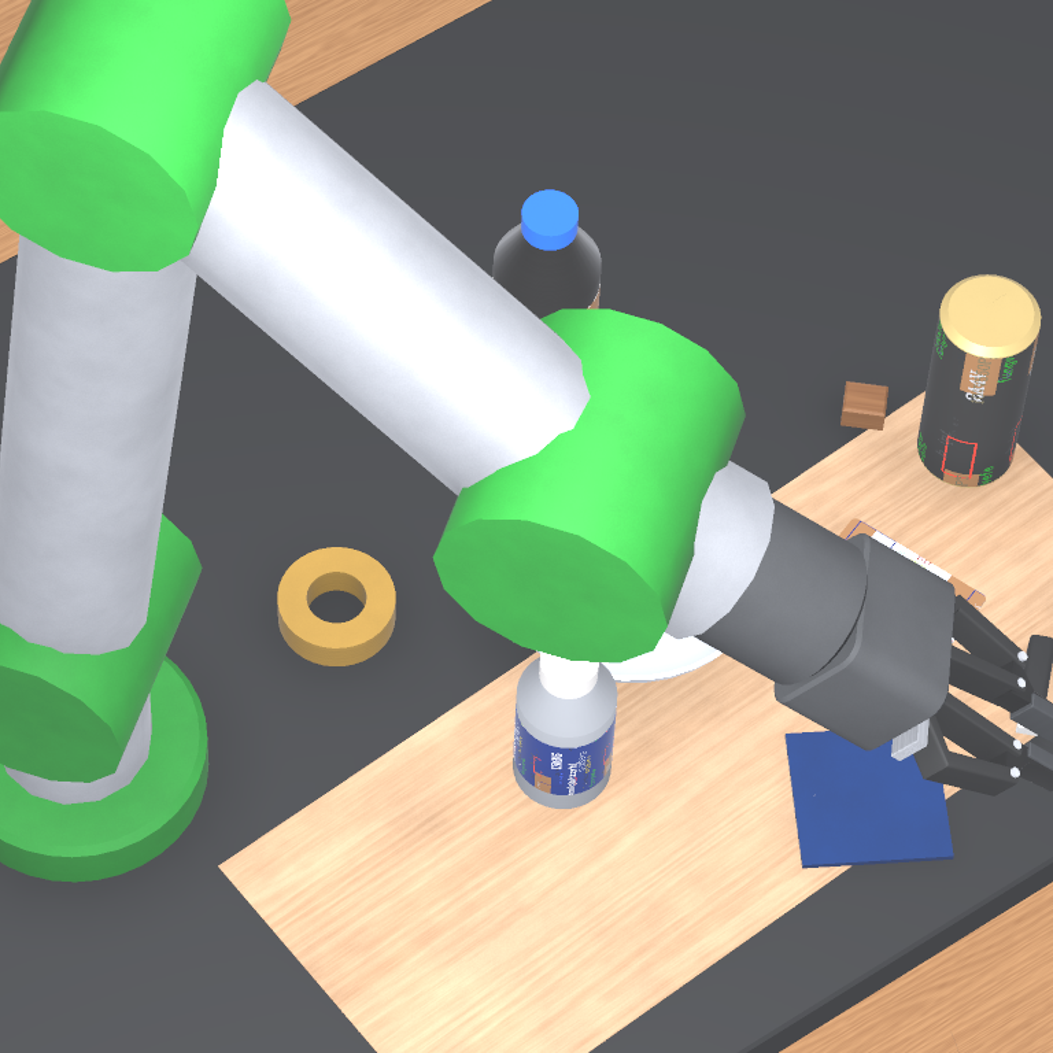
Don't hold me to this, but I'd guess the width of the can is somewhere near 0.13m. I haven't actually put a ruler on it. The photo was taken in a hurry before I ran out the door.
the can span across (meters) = 0.05
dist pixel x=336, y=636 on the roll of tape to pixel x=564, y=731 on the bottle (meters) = 0.16
